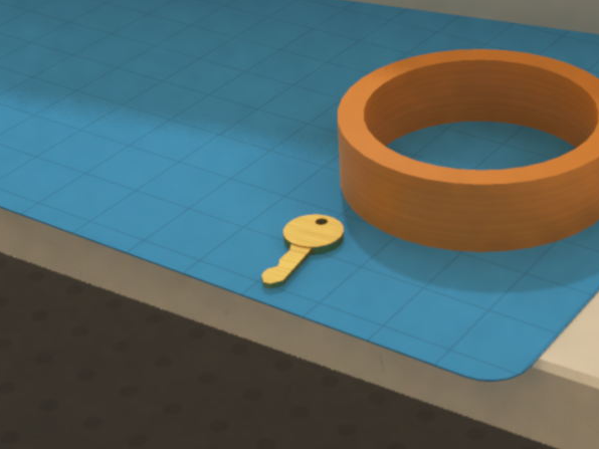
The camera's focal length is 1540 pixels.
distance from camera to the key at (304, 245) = 47.2 cm
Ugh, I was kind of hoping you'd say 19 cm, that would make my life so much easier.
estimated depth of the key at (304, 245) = 47.2 cm
